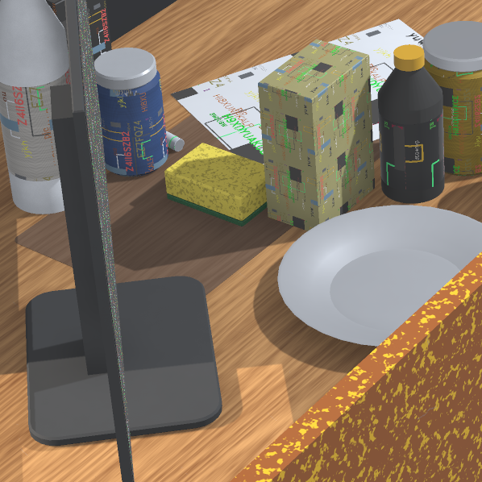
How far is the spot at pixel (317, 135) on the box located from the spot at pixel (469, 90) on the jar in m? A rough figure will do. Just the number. 0.2
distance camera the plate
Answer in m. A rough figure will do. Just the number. 2
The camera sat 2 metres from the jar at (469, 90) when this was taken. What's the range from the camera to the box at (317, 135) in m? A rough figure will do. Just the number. 1.9
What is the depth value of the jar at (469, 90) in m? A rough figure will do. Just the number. 2
